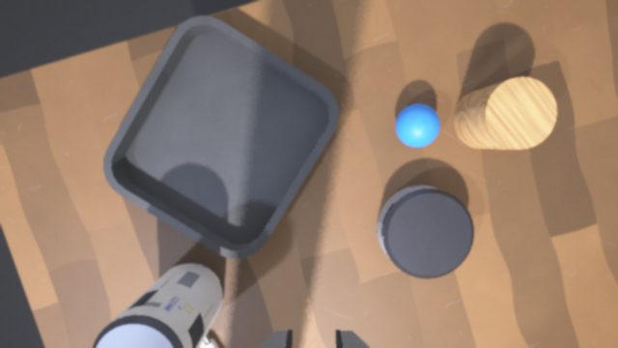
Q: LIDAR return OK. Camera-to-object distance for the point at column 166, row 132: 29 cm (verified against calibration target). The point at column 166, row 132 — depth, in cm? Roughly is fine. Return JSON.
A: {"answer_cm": 29}
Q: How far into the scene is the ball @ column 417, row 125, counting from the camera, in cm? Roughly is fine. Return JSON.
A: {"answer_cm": 26}
